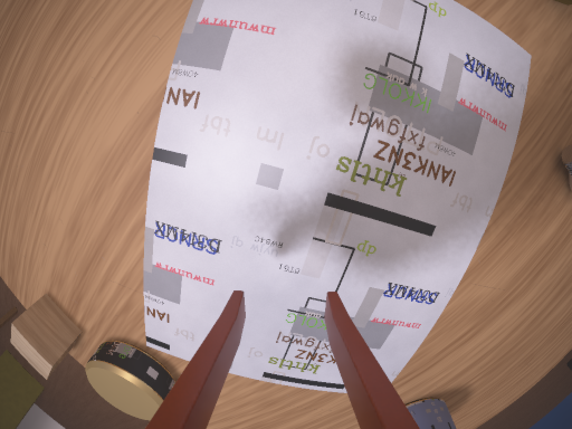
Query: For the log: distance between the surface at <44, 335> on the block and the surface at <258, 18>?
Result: 0.29 m
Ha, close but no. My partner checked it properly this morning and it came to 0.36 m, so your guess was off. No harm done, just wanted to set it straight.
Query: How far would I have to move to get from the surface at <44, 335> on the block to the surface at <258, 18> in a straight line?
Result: 0.36 m
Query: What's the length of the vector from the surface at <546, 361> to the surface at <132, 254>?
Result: 0.602 m
